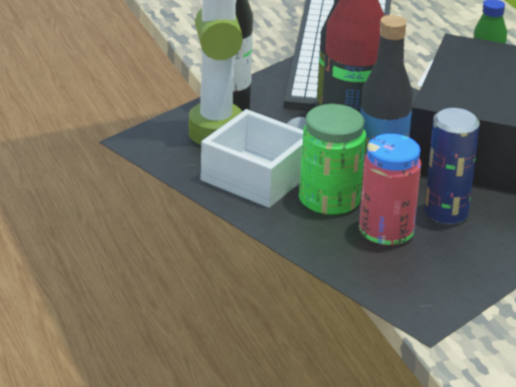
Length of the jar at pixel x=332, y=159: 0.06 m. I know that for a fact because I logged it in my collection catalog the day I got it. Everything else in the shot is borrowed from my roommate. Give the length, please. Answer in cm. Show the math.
Real size ≈ 6.0 cm, as given
No estimate is needed, so the answer is 6.0 cm.
